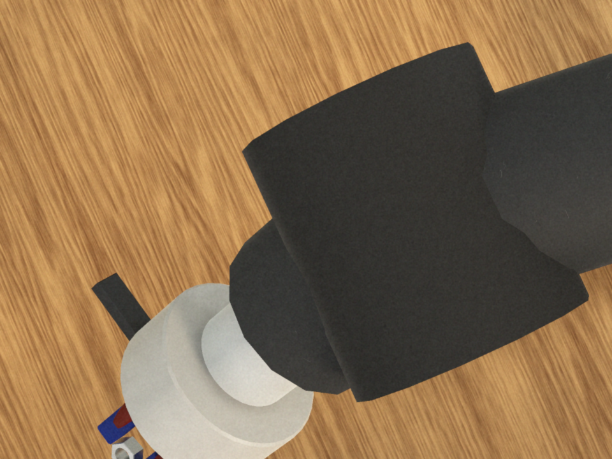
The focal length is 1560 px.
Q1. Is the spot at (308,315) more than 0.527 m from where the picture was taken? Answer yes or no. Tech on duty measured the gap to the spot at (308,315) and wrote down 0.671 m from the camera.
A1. yes

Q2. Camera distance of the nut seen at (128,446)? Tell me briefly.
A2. 0.821 m from the camera.

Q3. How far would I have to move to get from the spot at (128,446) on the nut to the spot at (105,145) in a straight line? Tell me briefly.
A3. Straight line: 0.458 m.

